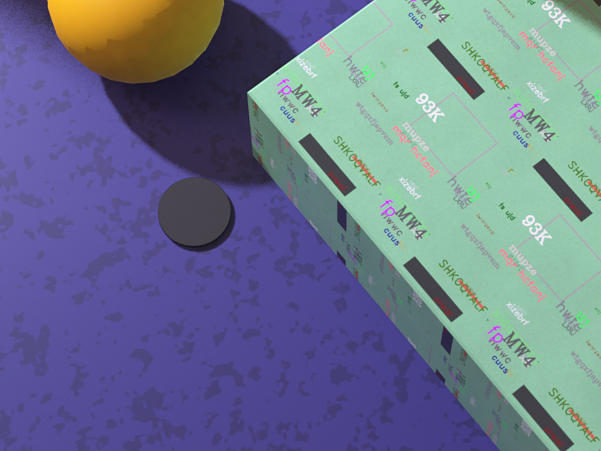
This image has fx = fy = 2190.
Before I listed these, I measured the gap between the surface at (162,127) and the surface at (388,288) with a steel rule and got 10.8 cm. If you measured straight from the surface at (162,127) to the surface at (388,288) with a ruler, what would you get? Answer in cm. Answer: 10.8 cm
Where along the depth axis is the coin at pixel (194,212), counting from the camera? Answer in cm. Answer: The camera is 75.1 cm from the coin at pixel (194,212).
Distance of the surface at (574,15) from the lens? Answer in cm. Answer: 71.2 cm.
